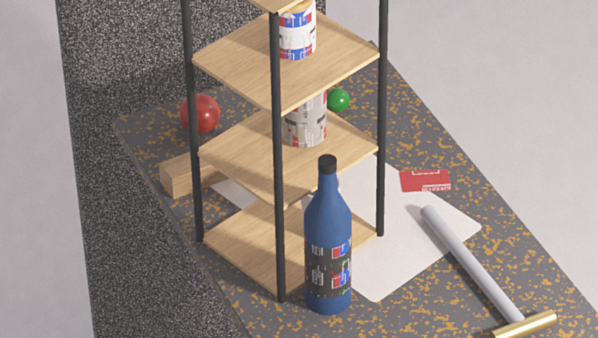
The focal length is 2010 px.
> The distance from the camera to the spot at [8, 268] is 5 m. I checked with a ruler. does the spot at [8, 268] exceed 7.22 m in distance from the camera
no
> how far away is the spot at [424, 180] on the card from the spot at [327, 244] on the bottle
Straight line: 0.43 m.
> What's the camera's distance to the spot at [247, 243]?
3.59 m.
